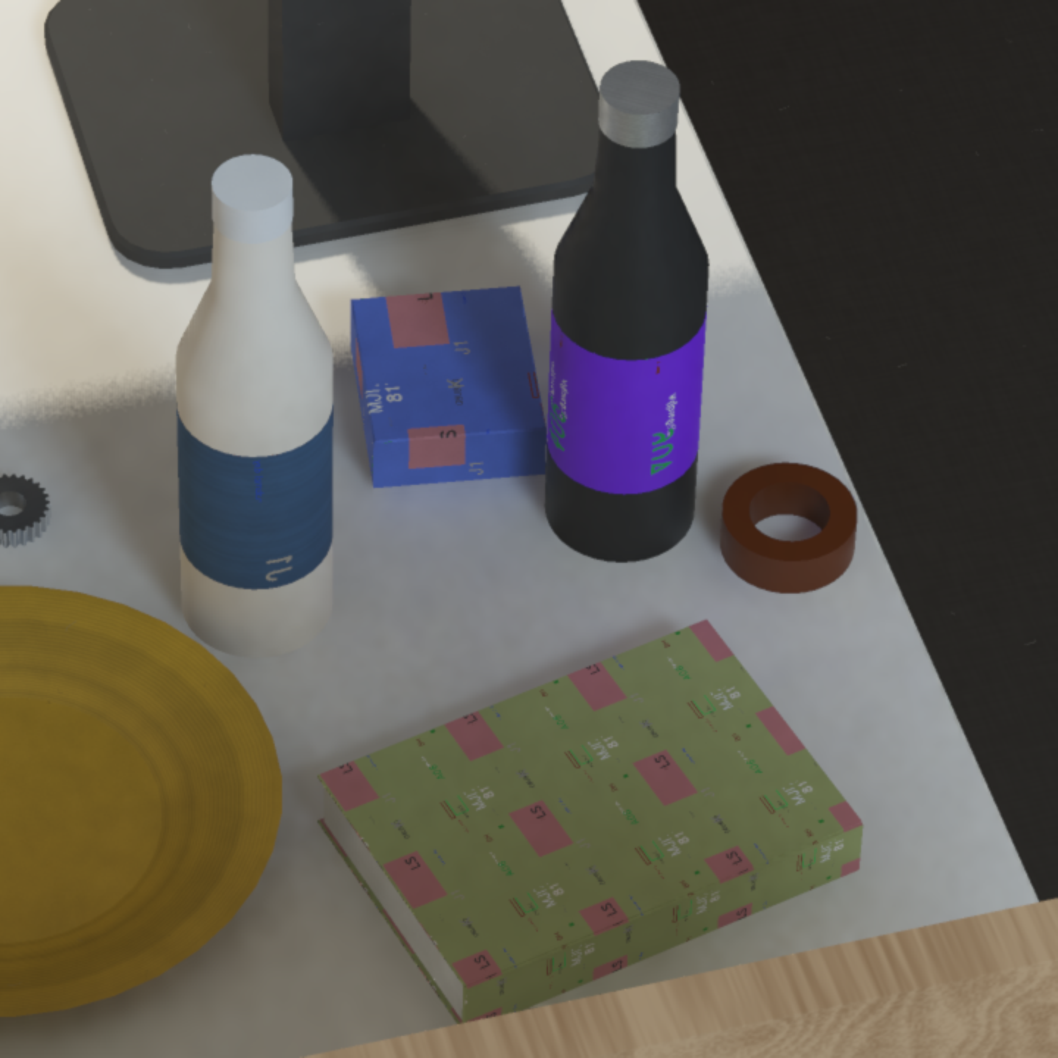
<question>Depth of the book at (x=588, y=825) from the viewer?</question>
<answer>2.5 m</answer>
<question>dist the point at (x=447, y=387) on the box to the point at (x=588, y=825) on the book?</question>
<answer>0.24 m</answer>
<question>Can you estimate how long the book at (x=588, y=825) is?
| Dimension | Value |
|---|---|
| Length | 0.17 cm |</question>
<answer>0.17 cm can't be right. It looks like about 0.17 m.</answer>
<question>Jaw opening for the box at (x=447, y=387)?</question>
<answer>0.07 m</answer>
